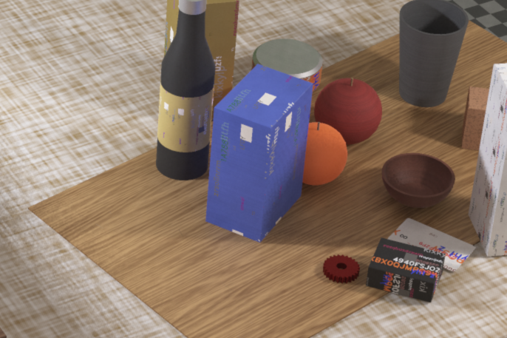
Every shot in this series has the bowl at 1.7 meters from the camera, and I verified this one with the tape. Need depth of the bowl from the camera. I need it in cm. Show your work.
Depth = 170.0 cm (as stated)
Answer: 170.0 cm
